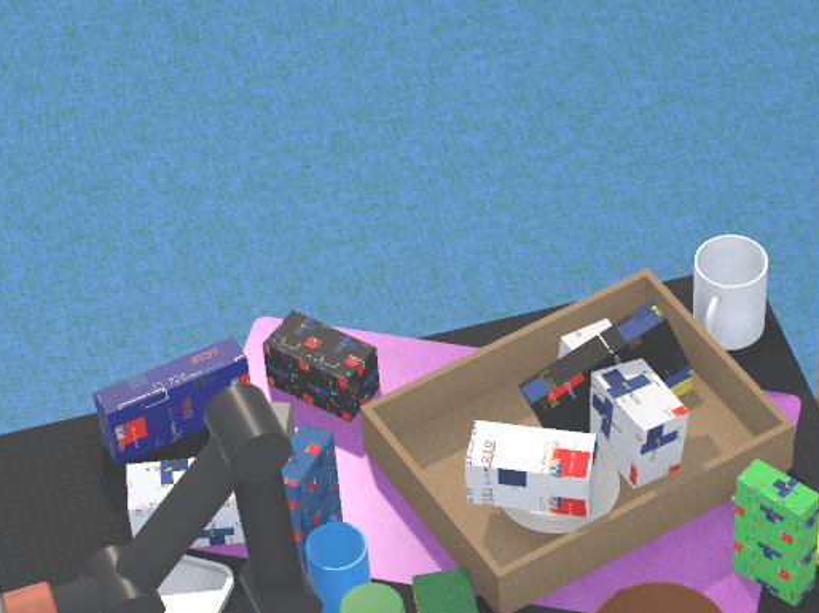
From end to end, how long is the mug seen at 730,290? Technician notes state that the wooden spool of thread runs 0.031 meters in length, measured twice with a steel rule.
0.13 meters.

